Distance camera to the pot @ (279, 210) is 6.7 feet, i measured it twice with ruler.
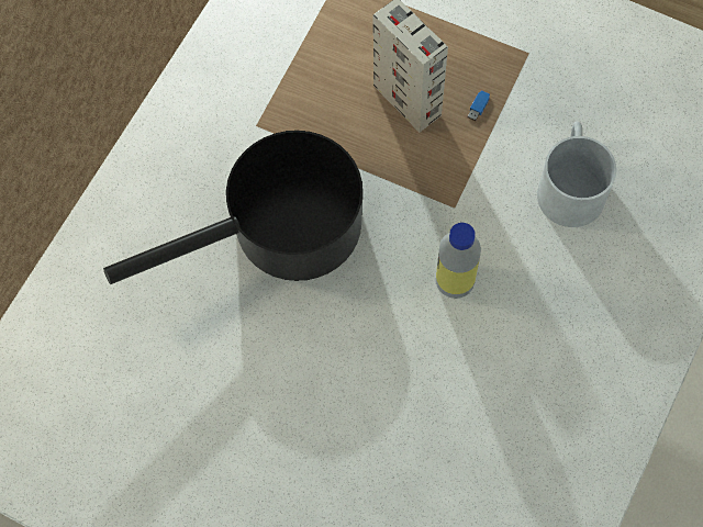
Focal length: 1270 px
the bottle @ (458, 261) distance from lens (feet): 6.1
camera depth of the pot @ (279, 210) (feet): 6.7
